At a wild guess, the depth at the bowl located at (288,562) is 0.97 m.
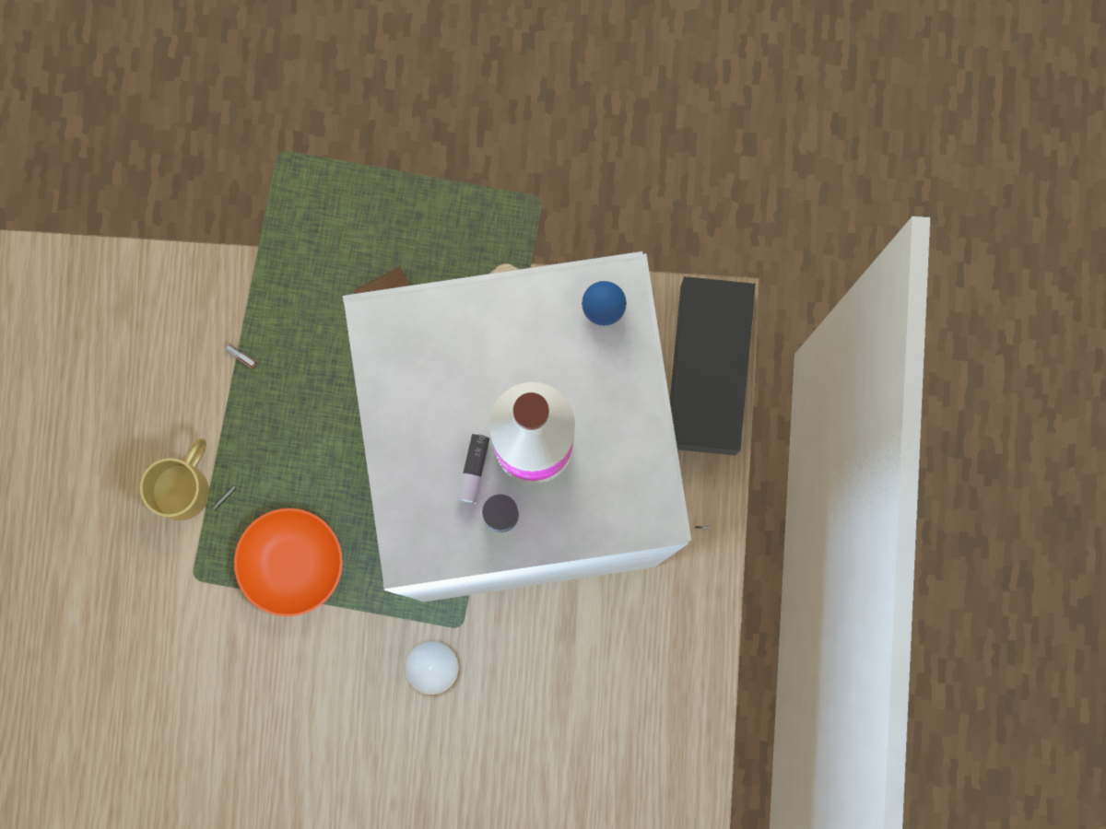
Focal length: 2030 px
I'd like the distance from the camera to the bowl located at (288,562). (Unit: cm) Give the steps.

Actual size ≈ 13.5 cm
Endpoints: (234, 562), (341, 562)
Size in pixels = 341 - 234 = 107 px
Depth = focal length × actual size / size in pixels = 2030 × 13.5 / 107 = 256.1 cm
